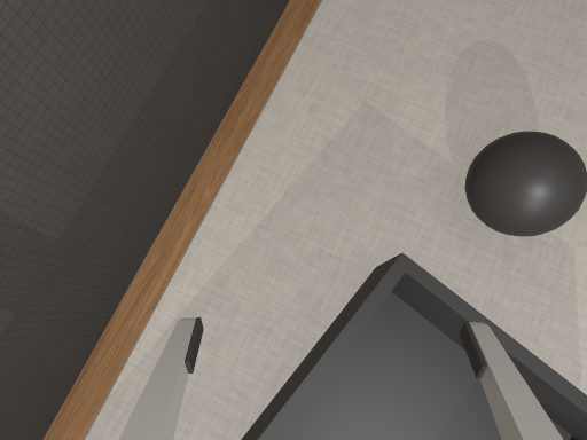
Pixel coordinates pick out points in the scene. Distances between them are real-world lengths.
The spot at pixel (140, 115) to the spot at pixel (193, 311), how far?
57.4 centimeters
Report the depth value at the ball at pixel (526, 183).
21.4 centimeters
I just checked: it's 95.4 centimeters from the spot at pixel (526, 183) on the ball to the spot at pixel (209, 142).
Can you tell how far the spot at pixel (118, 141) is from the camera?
69.6 centimeters
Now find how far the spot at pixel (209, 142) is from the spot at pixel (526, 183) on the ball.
95.4 centimeters
